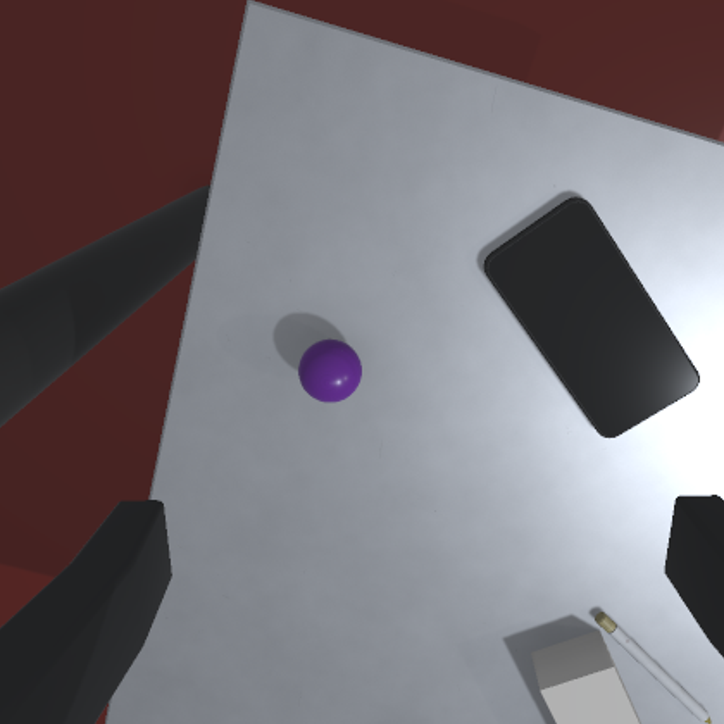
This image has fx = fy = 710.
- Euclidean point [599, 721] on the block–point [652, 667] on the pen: 2.3 inches.
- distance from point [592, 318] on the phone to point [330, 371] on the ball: 6.5 inches.
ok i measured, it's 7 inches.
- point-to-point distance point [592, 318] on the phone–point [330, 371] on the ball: 7 inches.
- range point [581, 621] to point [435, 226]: 13.4 inches.
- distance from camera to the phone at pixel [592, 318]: 18.6 inches.
